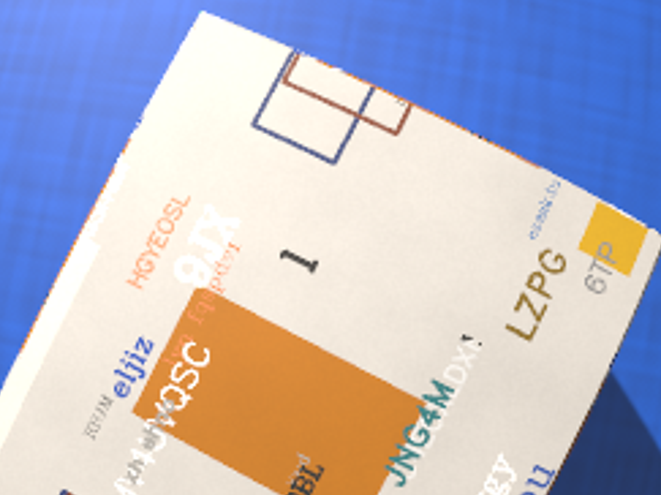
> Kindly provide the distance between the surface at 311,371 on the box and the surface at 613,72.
Looks like 6.4 inches.
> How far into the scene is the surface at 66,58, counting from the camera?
Roughly 9.6 inches from the viewpoint.
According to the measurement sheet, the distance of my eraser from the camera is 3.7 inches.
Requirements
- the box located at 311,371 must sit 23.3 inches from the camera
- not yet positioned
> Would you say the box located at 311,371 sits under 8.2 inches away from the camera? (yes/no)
yes
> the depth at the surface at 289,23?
Close to 9.5 inches.
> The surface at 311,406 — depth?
Depth: 5.3 inches.
